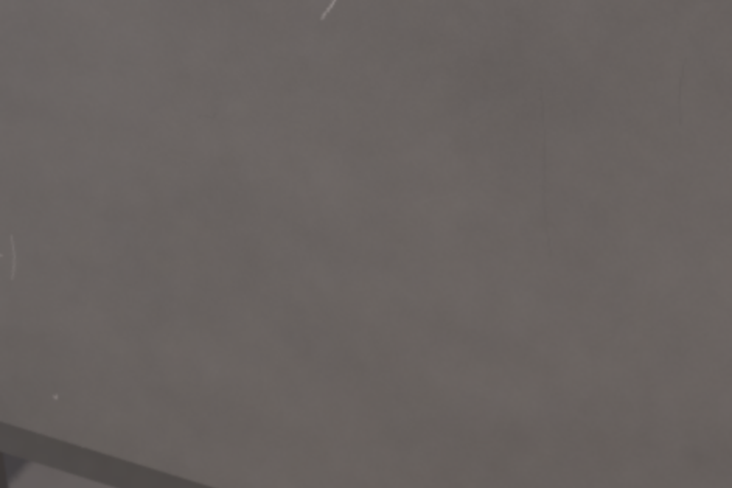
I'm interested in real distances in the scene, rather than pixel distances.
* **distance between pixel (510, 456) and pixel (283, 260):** 6.4cm
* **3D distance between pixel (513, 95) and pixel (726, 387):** 7.5cm
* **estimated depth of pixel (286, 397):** 58.6cm
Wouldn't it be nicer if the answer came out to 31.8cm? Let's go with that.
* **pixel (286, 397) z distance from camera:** 58.6cm
